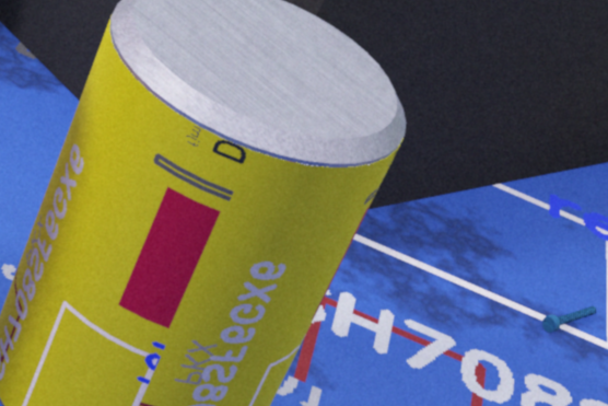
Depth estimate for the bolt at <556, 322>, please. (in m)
0.569 m
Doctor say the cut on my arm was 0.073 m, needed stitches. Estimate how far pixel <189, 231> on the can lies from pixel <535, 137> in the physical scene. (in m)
0.28 m
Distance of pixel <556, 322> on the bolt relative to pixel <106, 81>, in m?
0.23 m
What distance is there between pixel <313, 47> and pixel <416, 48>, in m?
0.135 m
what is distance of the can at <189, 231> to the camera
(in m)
0.385 m
